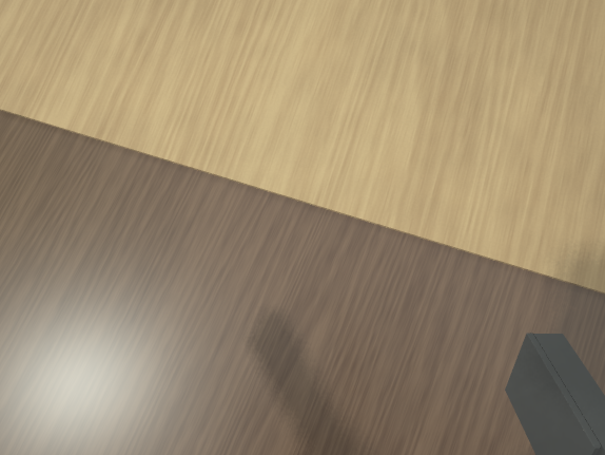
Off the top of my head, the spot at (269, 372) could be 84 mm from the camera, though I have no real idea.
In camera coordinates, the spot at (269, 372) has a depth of 193 mm.
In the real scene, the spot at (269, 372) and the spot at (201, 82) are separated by 129 mm, point to point.
